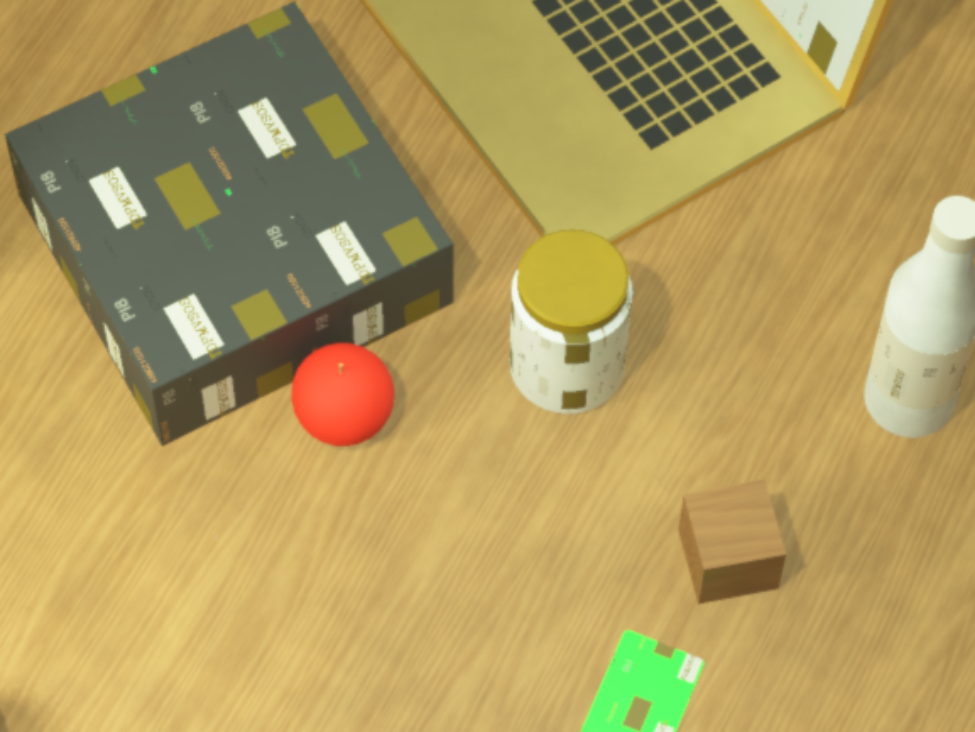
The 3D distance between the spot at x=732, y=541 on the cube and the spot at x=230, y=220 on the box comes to 39cm.
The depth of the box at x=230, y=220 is 201cm.
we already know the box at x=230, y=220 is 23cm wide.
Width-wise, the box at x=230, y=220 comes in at 23cm.
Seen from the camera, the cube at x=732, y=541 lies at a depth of 192cm.
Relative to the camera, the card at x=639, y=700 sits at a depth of 192cm.
